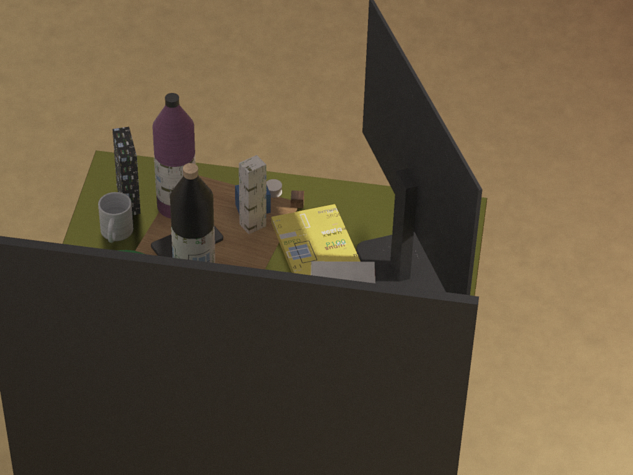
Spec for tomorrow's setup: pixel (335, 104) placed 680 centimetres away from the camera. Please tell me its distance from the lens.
542 centimetres
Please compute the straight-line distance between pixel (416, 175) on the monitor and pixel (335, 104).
180 centimetres
